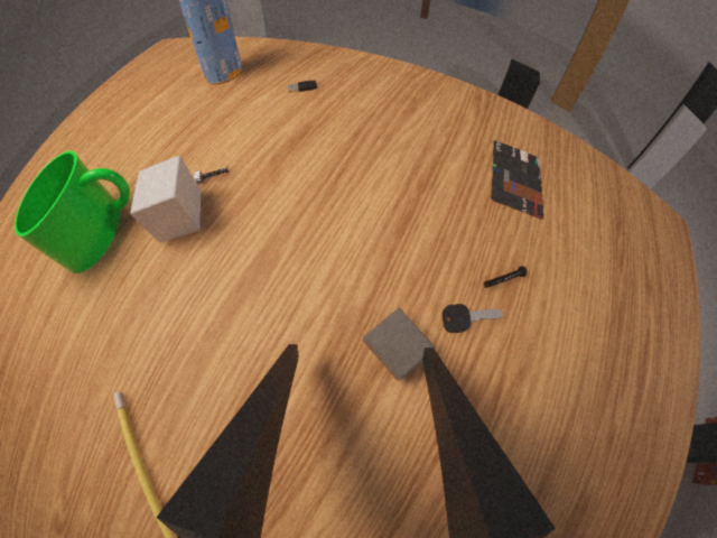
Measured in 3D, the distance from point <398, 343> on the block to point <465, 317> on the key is 5.3 cm.
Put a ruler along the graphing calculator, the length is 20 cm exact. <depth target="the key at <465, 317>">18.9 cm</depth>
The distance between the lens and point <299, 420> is 16.4 cm.
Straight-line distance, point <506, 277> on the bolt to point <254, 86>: 34.2 cm.
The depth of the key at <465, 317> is 18.9 cm.
